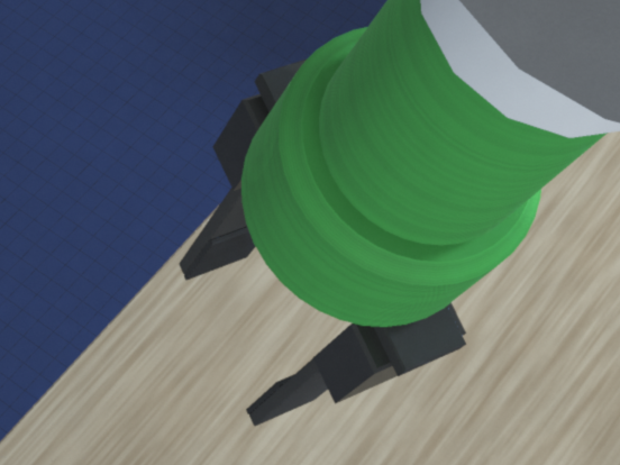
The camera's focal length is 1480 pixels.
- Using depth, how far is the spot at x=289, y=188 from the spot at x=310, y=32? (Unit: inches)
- Straight line: 71.2 inches.
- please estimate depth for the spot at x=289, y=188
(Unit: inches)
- Looks like 13.7 inches.
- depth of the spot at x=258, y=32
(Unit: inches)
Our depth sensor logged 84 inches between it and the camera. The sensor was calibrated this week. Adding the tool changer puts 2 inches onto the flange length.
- The depth is 84 inches.
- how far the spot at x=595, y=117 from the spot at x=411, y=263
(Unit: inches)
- I get 3.3 inches.
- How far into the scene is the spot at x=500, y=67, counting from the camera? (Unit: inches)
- It's 10.6 inches away.
